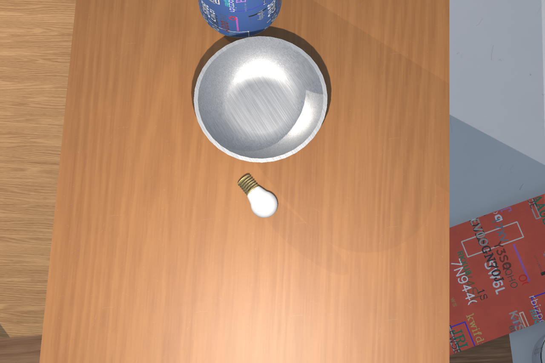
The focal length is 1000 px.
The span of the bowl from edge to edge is 10 centimeters.
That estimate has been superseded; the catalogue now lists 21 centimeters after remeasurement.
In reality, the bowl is 21 centimeters wide.
